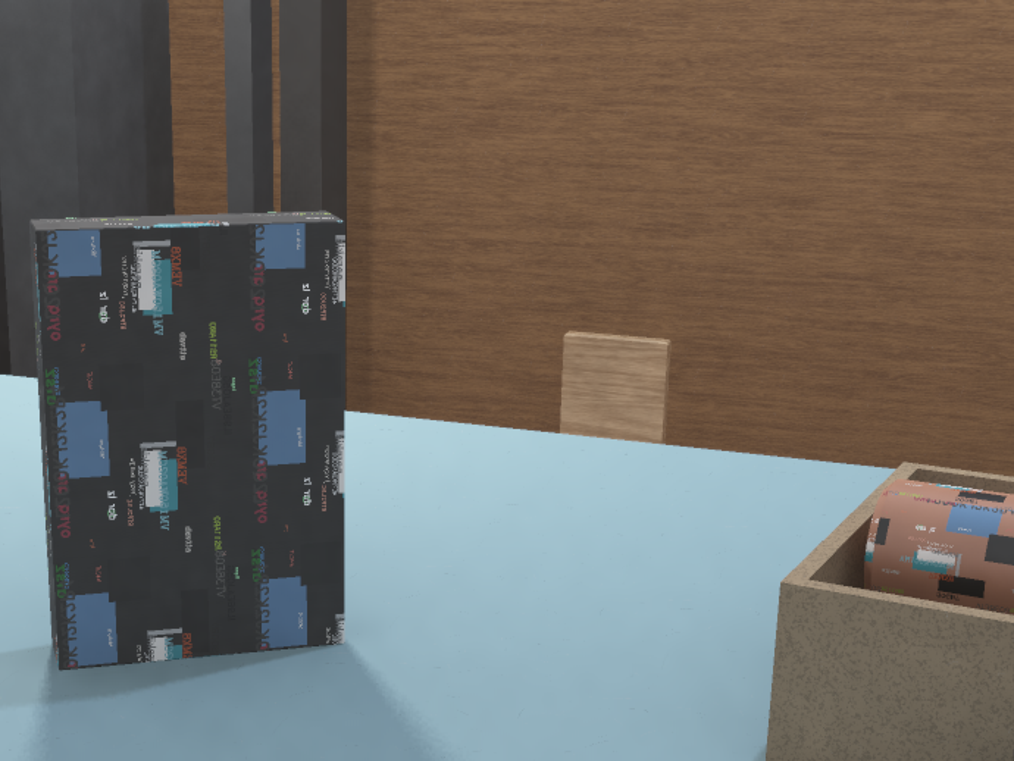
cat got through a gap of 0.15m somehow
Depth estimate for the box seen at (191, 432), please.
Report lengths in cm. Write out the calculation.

Physical size ≈ 20.3 cm
Edges: (42, 444), (344, 435)
Size in pixels = sqrt((344 - 42)^2 + (444 - 435)^2) = 302 px
Focal length ≈ 1730 px
Depth = focal length * physical size / size in pixels = 1730 * 20.3 / 302 = 116.3 cm
